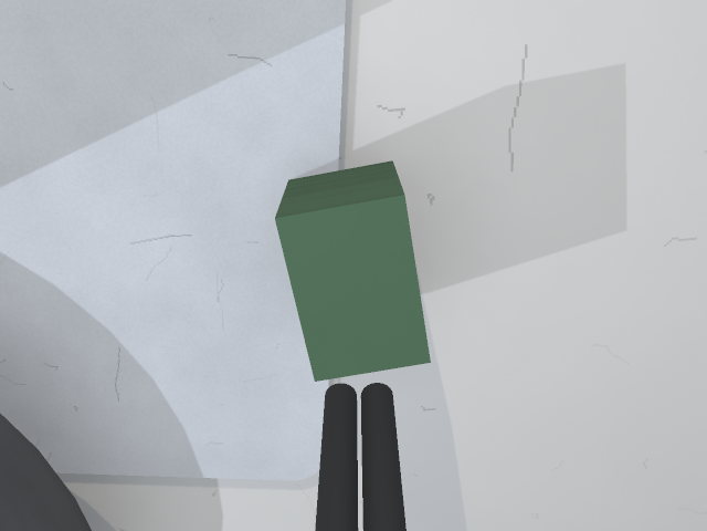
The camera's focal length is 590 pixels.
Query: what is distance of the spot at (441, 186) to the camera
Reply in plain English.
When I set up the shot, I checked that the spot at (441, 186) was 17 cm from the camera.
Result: Relative to the camera, the spot at (441, 186) sits at a depth of 17 cm.
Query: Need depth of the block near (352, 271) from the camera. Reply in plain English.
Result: Measured from the camera, the block near (352, 271) is 13.8 cm away.
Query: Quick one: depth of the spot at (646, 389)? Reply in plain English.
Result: The depth of the spot at (646, 389) is 19.8 cm.
